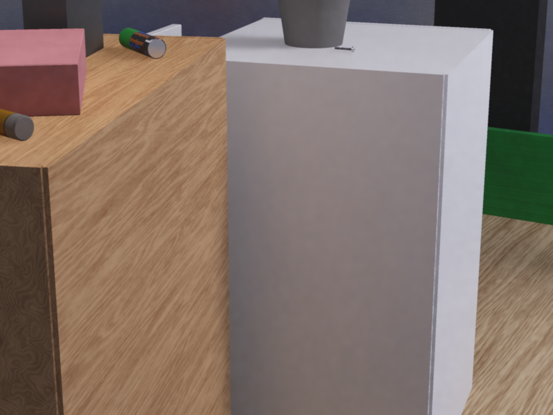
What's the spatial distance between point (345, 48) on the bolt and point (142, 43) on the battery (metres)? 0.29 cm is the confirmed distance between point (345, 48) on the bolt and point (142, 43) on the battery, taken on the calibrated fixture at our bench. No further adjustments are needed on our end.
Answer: 0.29 cm can't be right. It looks like about 0.289 m.
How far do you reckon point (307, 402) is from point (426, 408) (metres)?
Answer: 0.132 m
